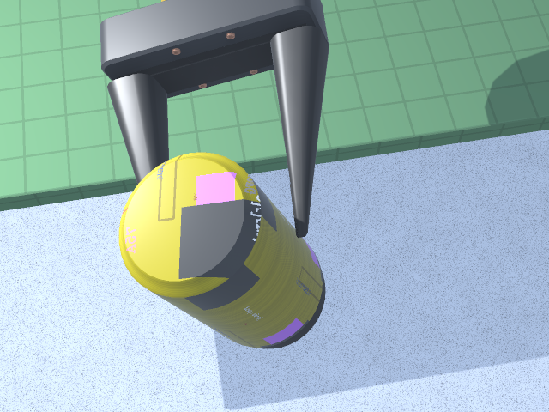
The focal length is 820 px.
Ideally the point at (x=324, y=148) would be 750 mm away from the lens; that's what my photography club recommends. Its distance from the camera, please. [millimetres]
862
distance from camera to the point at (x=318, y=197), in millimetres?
1652
